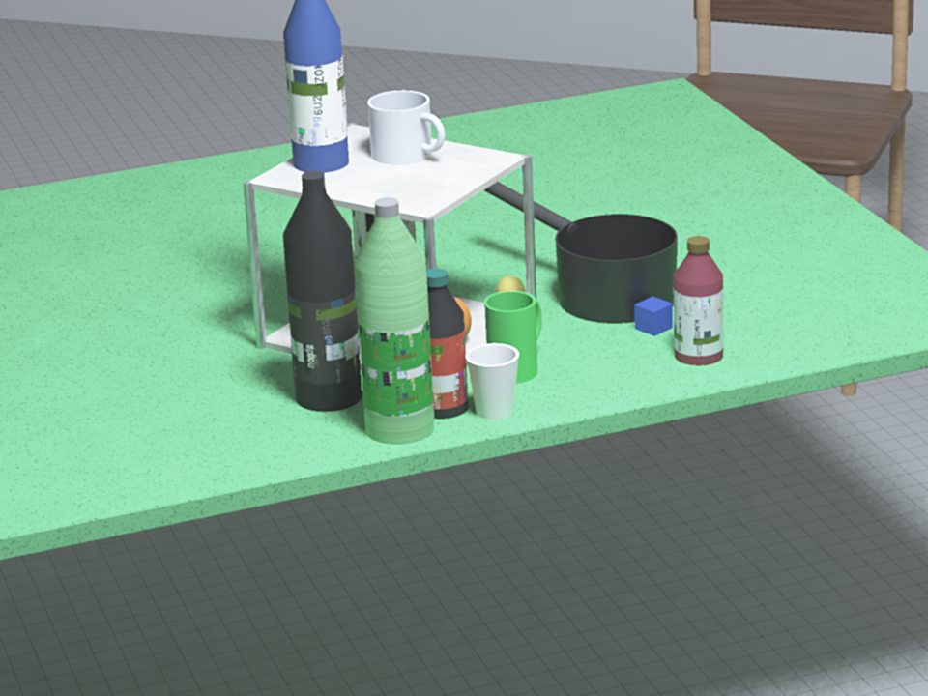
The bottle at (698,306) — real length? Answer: 0.17 meters.
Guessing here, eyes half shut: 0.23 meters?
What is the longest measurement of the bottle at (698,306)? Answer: 0.17 meters.
